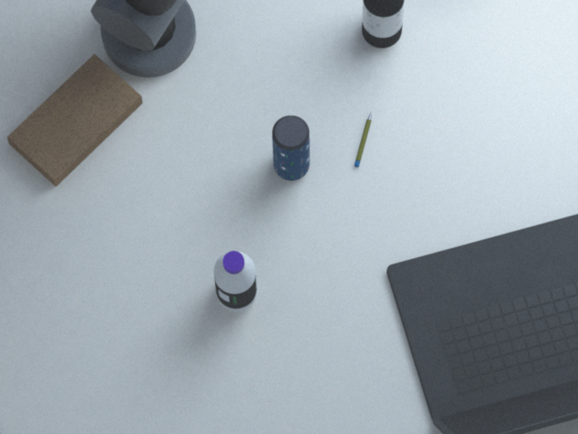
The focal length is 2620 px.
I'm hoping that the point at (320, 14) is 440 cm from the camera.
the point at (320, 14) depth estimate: 390 cm
